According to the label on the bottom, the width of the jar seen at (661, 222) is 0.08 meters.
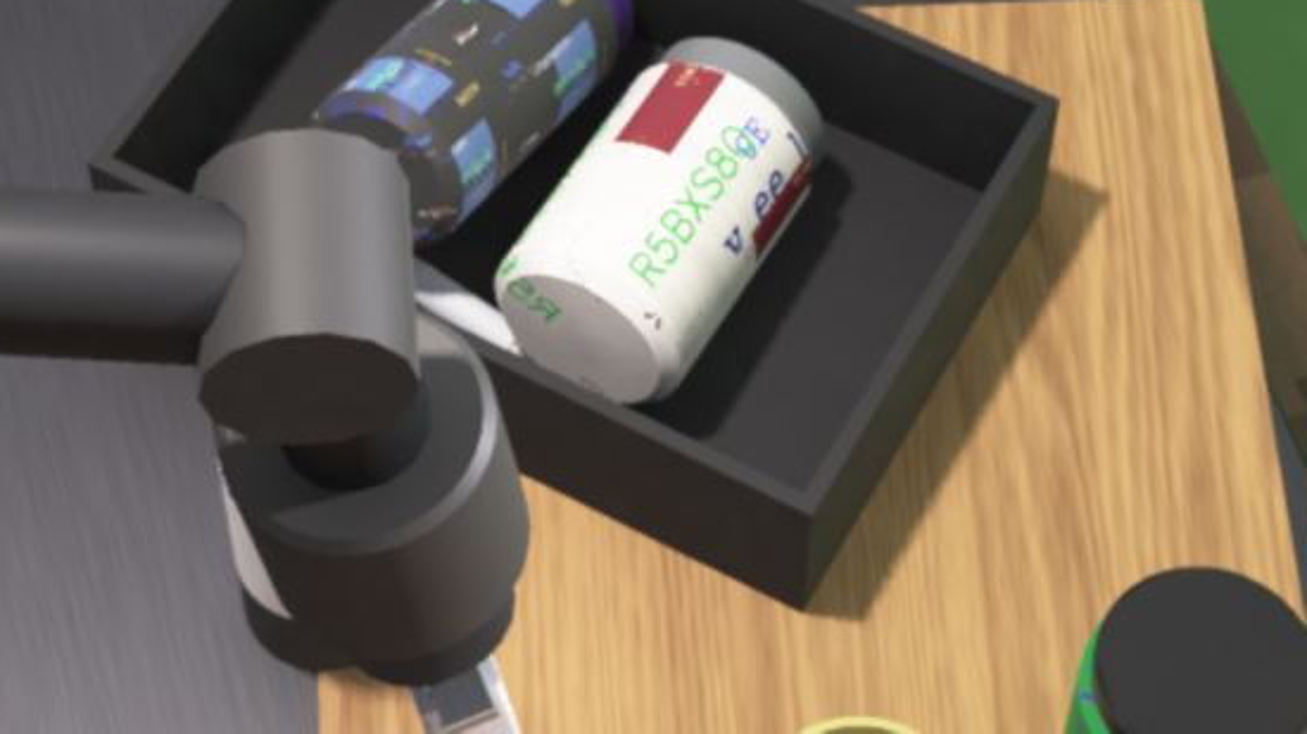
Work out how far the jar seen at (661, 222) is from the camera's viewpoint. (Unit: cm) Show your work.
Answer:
Physical size ≈ 8.0 cm (your figure)
Opposite edges: (578, 160), (749, 276)
Size in pixels = √((749 − 578)² + (276 − 160)²) = 207 px
Focal length ≈ 3760 px
Depth = focal length × physical size / size in pixels = 3760 × 8.0 / 207 = 145.3 cm
